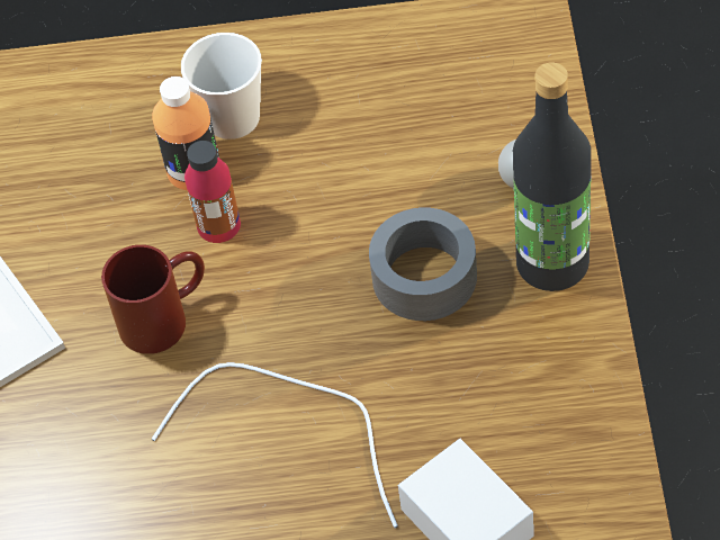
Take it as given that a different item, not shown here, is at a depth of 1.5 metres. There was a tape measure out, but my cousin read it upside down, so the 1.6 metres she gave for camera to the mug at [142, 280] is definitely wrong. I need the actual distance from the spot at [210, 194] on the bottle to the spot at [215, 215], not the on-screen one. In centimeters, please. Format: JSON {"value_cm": 4}
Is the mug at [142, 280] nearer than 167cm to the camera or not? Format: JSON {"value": false}
